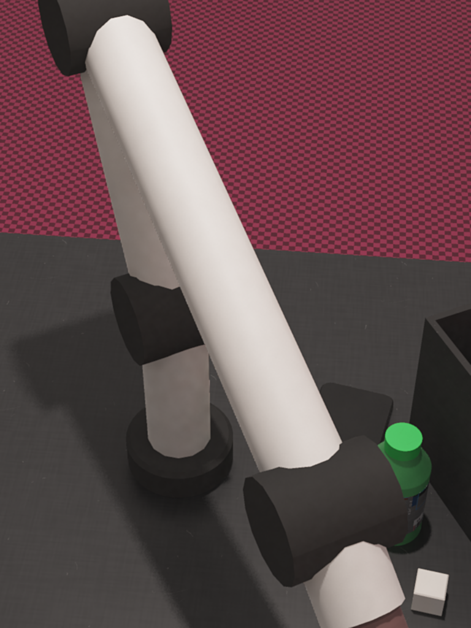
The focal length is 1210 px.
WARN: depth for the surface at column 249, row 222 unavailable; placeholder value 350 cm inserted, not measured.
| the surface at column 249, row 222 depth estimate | 267 cm |
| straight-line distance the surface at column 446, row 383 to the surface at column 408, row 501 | 10 cm |
